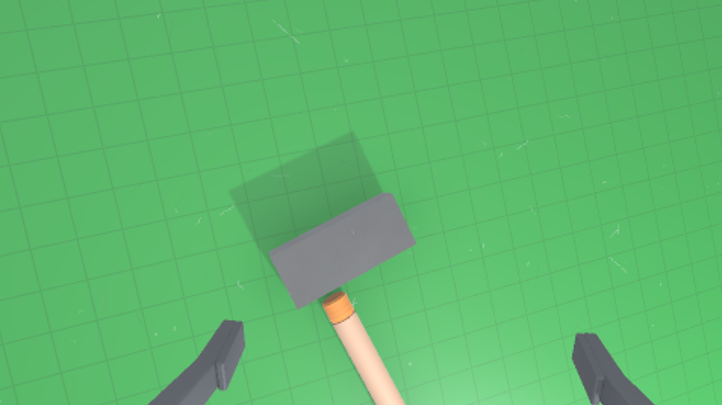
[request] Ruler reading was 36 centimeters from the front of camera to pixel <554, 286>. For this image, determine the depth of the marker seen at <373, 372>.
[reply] about 32 centimeters
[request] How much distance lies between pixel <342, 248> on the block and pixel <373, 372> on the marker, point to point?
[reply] about 7.9 centimeters
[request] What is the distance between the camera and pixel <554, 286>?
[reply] 36 centimeters
